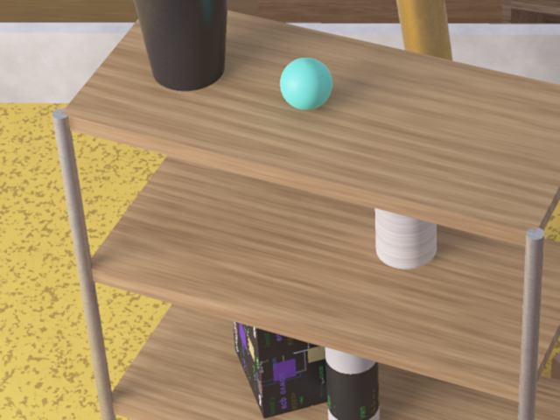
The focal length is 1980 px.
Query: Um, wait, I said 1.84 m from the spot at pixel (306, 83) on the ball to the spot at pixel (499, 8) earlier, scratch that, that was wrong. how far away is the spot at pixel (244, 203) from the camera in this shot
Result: 1.69 m
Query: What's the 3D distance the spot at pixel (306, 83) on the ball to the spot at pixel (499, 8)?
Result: 2.19 m
